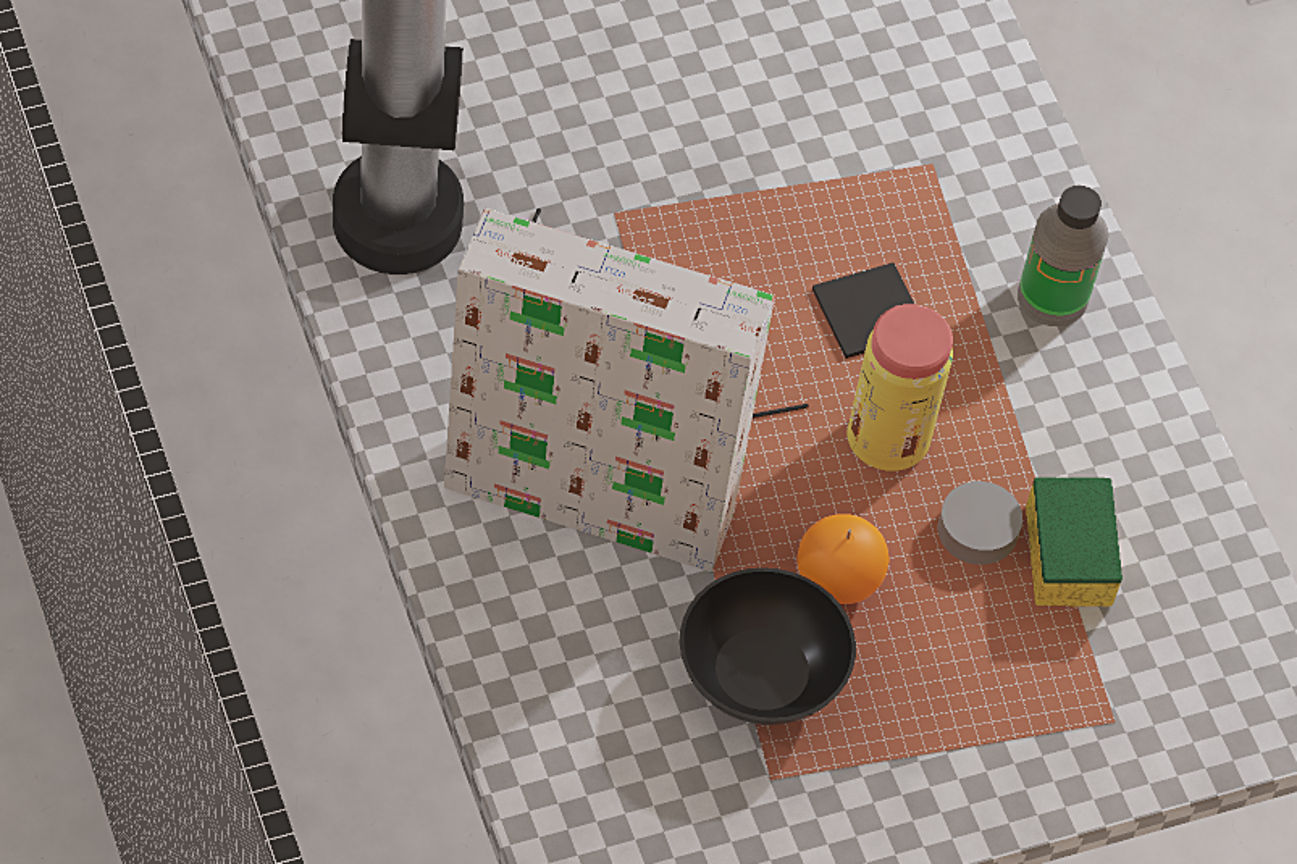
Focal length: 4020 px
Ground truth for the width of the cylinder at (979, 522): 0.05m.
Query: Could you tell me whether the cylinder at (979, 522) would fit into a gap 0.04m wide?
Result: No.
